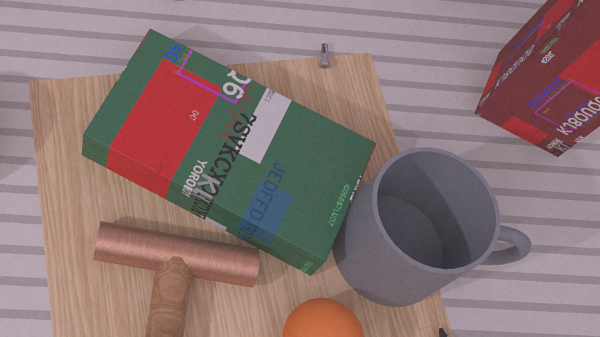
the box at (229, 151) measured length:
0.184 metres
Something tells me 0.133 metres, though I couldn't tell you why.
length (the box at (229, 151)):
0.184 metres
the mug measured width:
0.118 metres
